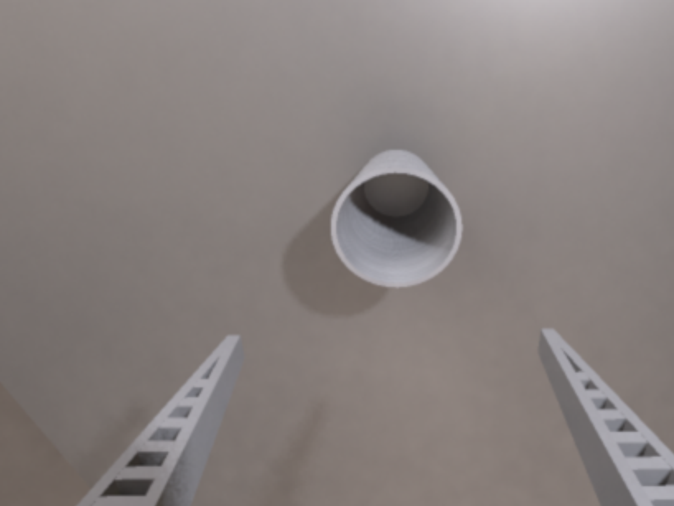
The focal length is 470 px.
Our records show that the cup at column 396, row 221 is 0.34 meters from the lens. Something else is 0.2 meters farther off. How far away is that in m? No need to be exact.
0.54 meters

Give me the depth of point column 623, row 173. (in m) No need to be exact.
0.31 meters

